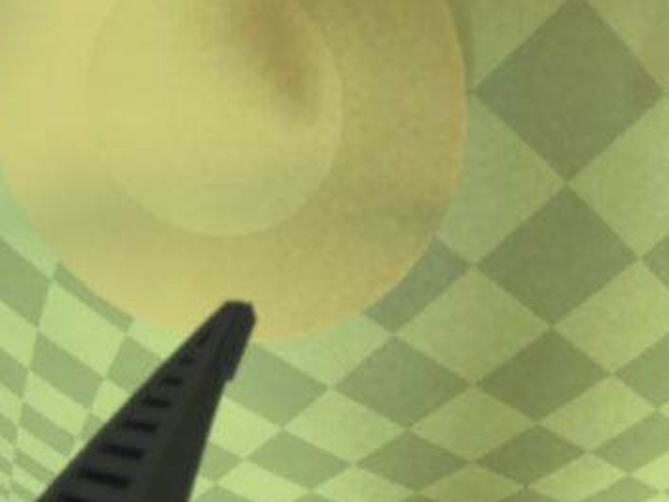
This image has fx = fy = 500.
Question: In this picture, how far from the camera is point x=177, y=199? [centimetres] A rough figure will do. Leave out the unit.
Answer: 18

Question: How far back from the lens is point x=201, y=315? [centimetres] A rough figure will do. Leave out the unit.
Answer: 19

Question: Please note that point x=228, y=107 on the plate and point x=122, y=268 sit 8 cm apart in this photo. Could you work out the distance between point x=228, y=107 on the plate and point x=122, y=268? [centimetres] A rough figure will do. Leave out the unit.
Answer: 8

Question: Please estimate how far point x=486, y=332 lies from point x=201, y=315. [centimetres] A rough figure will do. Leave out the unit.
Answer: 12

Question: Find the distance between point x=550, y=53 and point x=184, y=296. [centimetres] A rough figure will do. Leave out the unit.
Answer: 16

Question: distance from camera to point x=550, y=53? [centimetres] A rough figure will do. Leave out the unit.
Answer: 14

